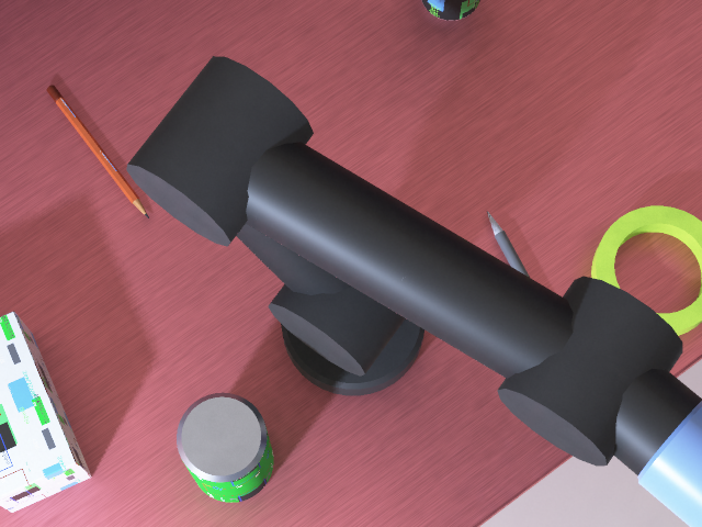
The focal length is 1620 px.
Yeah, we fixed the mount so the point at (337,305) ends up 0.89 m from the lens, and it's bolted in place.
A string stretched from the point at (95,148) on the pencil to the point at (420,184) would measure 0.211 m.
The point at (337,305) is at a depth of 0.89 m.
